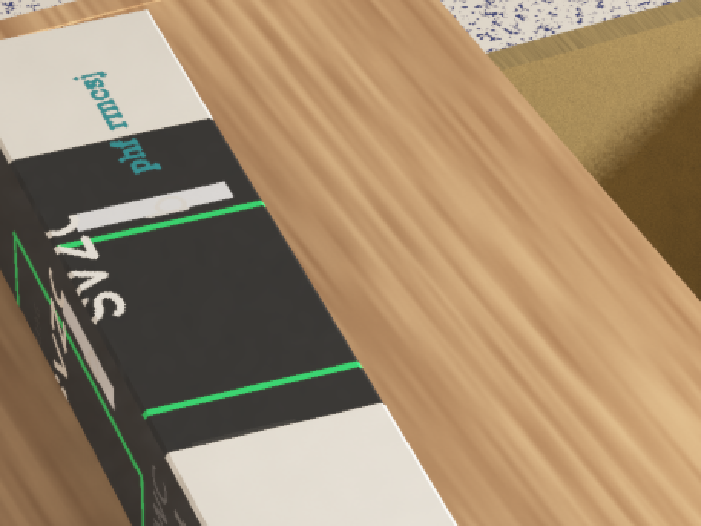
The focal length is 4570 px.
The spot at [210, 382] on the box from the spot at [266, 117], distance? Roughly 5.8 inches.
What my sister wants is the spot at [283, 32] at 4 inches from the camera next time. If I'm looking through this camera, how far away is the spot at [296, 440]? About 34.6 inches from the camera.
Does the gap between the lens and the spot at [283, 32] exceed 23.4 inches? Yes.
